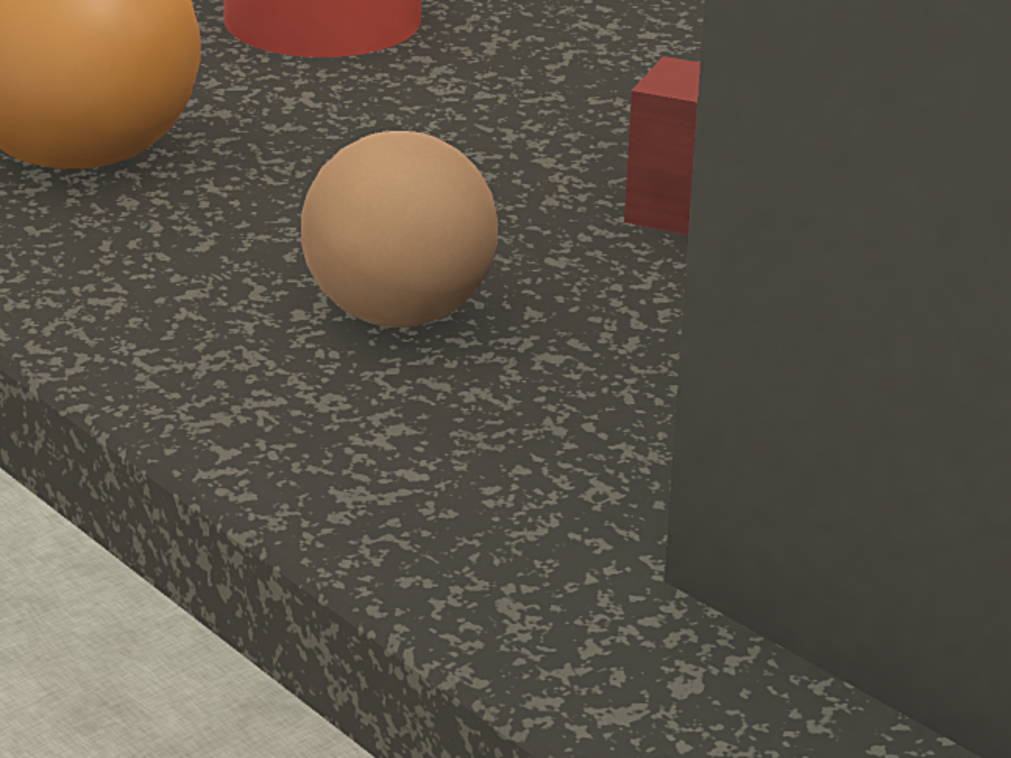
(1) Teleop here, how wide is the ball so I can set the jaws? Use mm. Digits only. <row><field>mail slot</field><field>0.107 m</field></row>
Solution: 42
